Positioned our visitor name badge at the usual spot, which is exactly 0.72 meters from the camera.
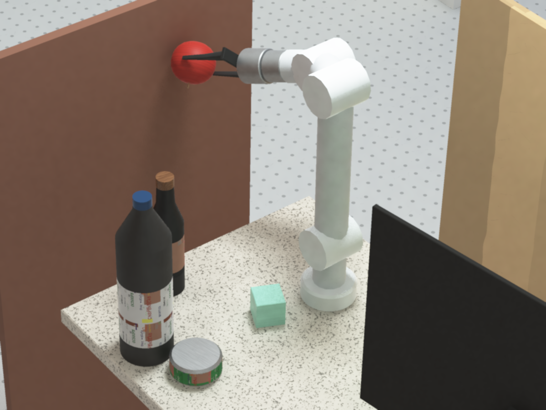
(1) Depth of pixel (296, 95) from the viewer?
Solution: 4.88 meters
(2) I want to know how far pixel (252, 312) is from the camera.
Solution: 3.04 meters
